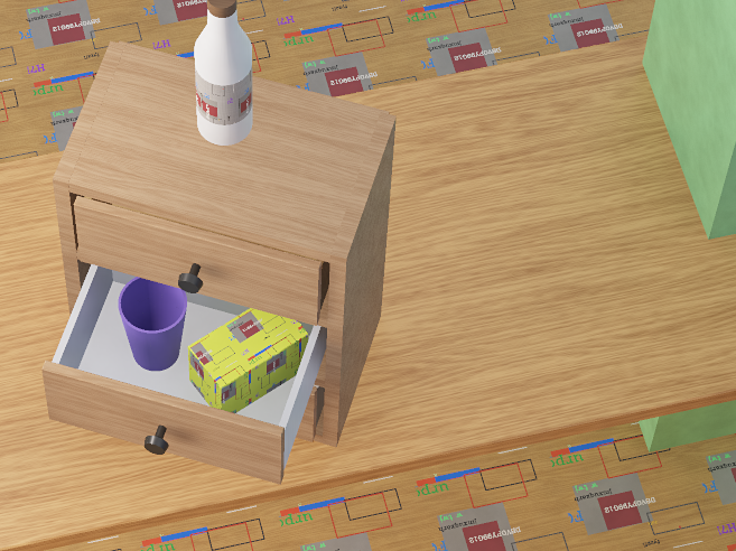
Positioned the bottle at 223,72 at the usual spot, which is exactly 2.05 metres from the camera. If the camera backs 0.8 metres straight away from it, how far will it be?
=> 2.85 metres
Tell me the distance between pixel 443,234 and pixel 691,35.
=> 0.29 metres
